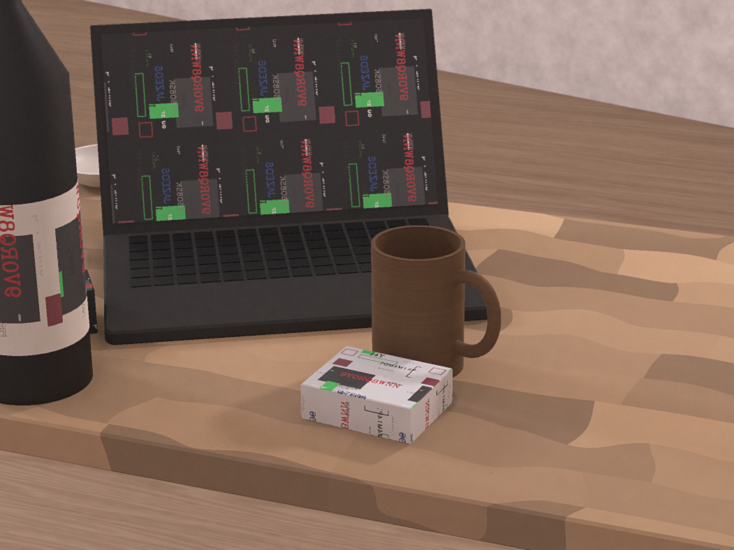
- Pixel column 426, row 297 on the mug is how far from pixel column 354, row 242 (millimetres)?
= 257
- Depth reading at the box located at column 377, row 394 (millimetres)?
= 1204
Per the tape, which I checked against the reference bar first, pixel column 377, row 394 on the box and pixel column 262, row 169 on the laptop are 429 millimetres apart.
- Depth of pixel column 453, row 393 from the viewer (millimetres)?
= 1365
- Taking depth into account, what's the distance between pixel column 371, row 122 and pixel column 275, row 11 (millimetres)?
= 3760
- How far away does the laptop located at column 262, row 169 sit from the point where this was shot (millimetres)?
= 1666
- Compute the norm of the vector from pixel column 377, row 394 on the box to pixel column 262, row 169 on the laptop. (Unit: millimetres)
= 429
